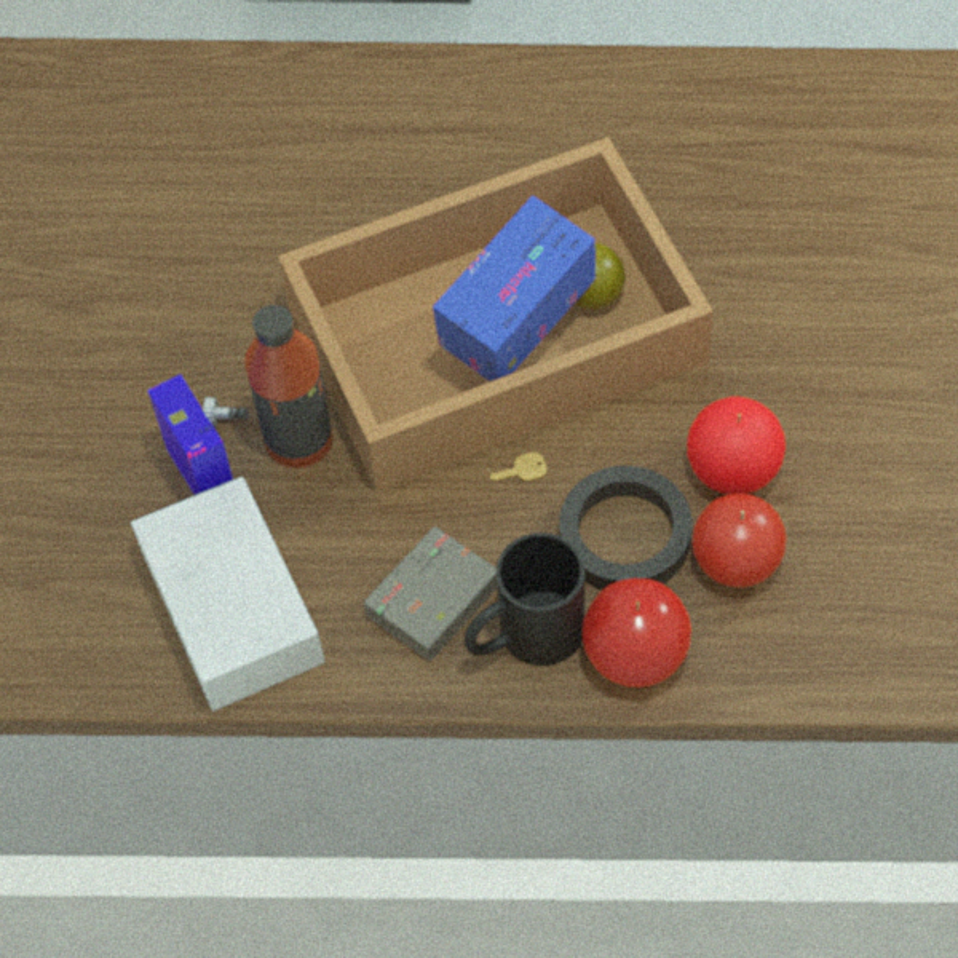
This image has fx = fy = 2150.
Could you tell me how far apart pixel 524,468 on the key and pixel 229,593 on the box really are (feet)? 0.9 feet
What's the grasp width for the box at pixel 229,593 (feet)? 0.3 feet
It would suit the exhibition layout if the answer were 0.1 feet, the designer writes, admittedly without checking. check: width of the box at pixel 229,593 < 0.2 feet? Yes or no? no
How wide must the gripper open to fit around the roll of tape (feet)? 0.3 feet
